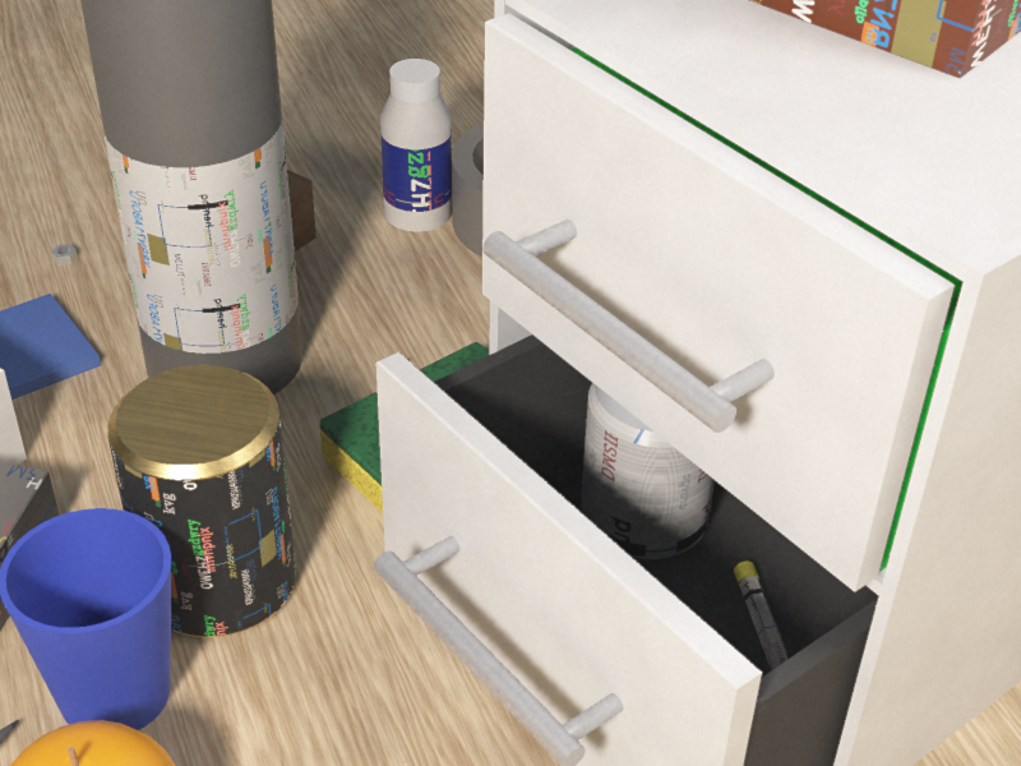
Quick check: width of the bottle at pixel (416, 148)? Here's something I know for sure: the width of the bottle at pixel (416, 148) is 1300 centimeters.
It looks closer to 4.2 centimeters, so I'd double-check that 1300 centimeters.
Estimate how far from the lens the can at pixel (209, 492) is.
Close to 64.1 centimeters.
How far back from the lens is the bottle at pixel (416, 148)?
Around 91.8 centimeters.
